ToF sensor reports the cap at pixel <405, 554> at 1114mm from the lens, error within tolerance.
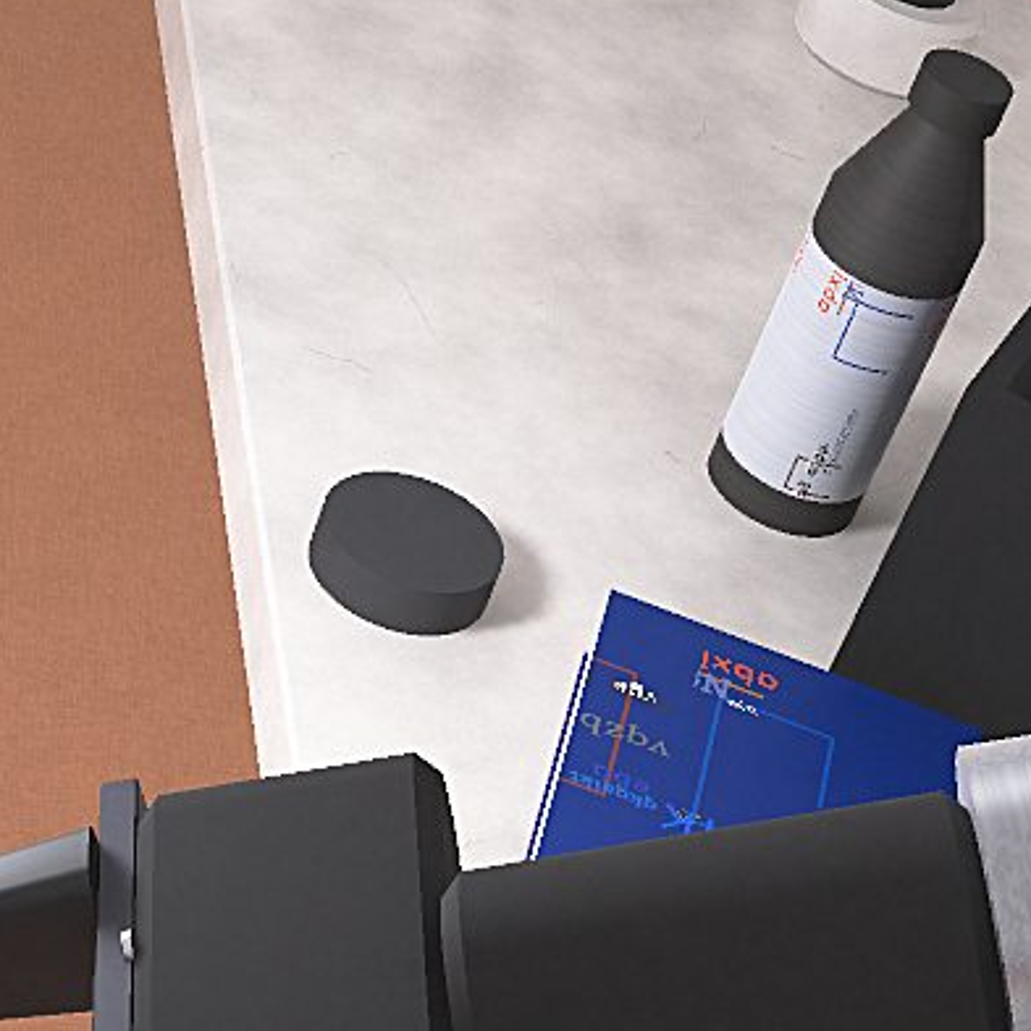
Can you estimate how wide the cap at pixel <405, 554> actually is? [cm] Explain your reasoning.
Depth = 111.4 cm, as given
Edges: (319, 519), (492, 588)
Size in pixels = sqrt((492 - 319)^2 + (588 - 519)^2) = 186 px
Focal length ≈ 3660 px
Actual size = depth * size in pixels / focal length = 111.4 * 186 / 3660 = 5.7 cm
